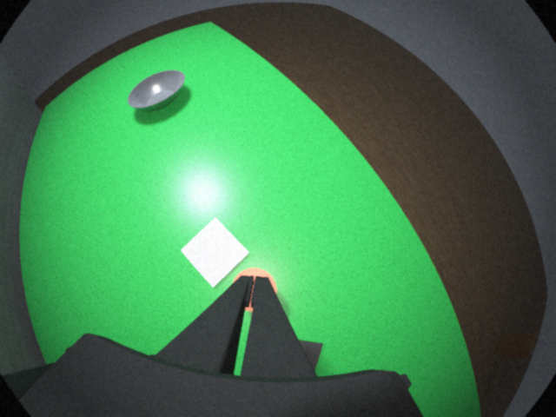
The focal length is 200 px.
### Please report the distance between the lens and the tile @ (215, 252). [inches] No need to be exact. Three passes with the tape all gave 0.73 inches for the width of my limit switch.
9

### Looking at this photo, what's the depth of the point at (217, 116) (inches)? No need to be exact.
12

